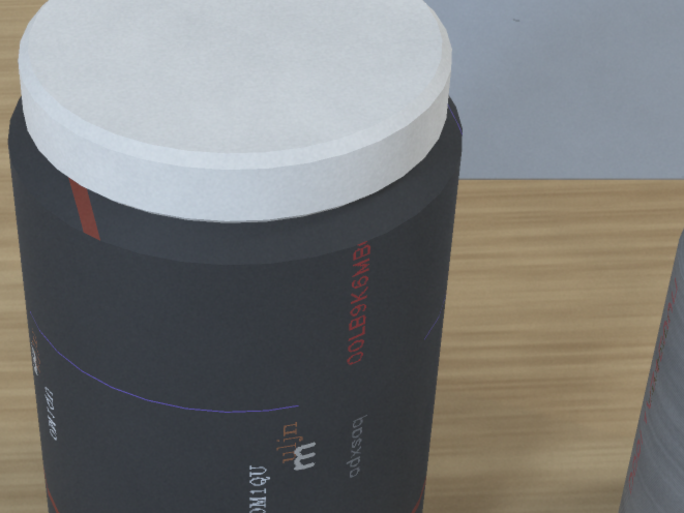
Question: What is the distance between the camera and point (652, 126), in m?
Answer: 0.549

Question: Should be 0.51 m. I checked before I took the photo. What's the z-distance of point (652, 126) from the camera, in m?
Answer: 0.51

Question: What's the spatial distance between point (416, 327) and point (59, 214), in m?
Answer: 0.069

